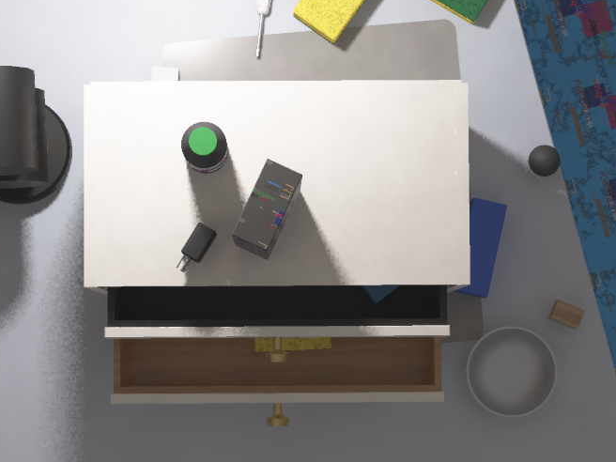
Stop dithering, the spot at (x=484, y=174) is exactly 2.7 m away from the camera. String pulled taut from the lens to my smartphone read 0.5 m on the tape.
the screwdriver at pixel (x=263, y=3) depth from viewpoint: 2.7 m.
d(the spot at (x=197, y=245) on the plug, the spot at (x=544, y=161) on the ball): 0.6 m.
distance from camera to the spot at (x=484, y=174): 2.7 m.
